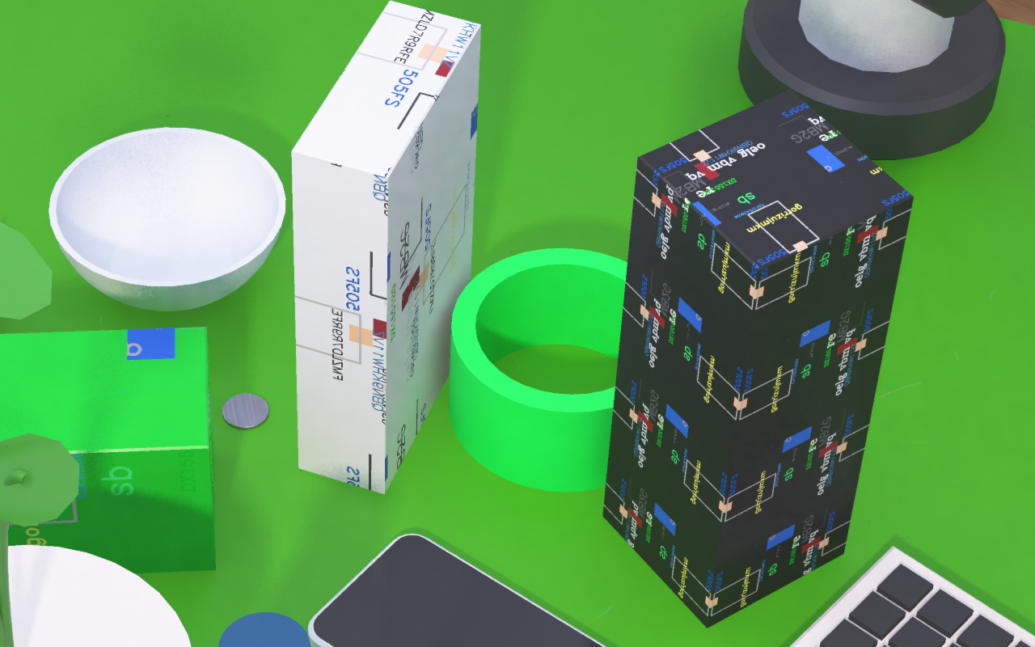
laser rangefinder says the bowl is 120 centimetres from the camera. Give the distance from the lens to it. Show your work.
Depth ~ 120.0 cm (from the question)
Answer: 120.0 cm
